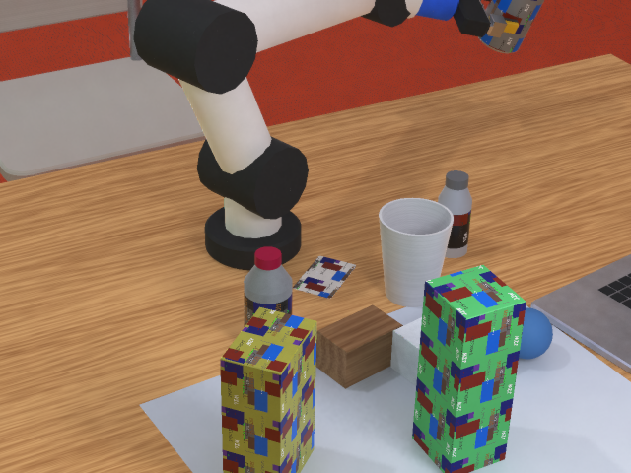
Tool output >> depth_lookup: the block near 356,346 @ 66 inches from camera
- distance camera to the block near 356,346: 66 inches
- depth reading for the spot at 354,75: 183 inches
